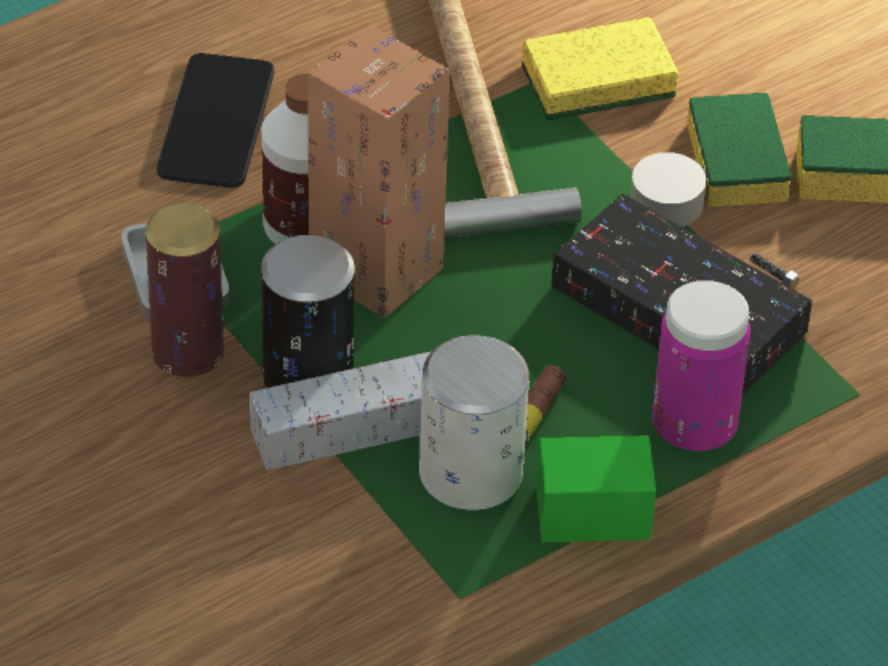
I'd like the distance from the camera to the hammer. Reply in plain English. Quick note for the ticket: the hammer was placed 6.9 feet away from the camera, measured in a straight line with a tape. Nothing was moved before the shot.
It's 6.9 feet away.
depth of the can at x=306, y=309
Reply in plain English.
Depth: 6.2 feet.
